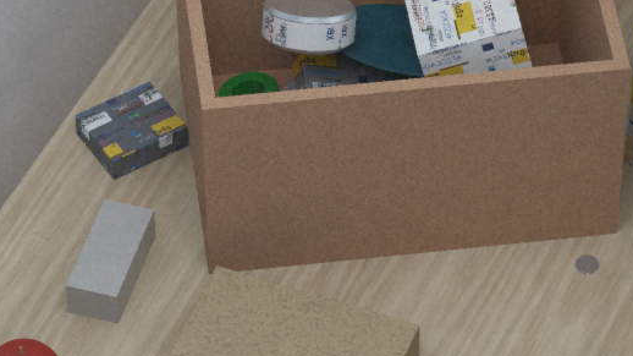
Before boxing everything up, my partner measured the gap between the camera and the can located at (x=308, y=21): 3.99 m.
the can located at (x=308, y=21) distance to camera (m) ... 3.99
